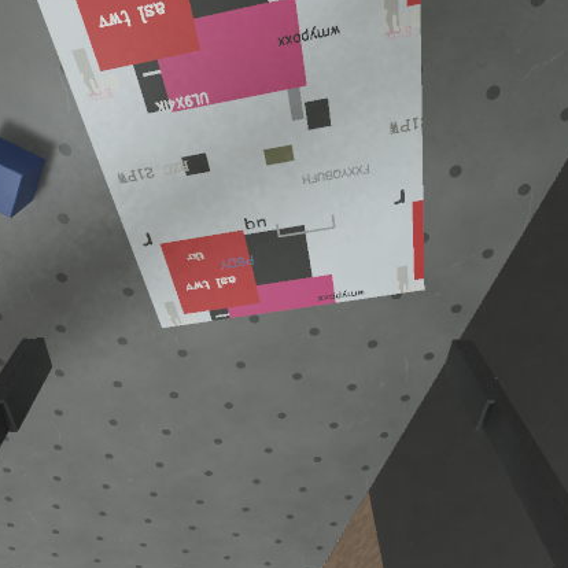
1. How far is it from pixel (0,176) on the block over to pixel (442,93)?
0.272 m or so.
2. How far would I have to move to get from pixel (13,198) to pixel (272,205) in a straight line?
Looks like 0.164 m.
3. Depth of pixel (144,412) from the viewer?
Its depth is about 0.421 m.
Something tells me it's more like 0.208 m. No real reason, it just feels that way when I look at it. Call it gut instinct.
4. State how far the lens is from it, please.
Pixel (144,412) sits about 0.421 m away.
